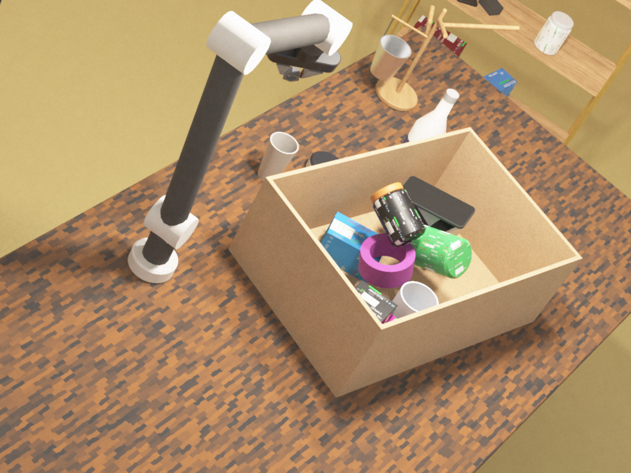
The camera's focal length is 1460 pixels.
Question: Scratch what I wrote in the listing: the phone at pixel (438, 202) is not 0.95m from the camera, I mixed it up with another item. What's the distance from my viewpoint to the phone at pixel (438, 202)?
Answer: The phone at pixel (438, 202) sits about 3.12m away.

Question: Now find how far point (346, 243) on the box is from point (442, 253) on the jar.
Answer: About 0.21m apart.

